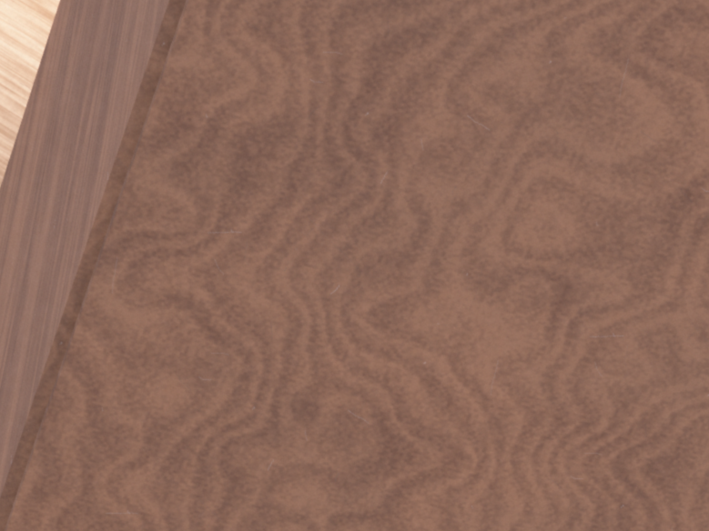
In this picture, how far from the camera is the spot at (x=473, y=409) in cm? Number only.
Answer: 97.3
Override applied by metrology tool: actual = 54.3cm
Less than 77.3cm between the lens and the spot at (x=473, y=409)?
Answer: yes
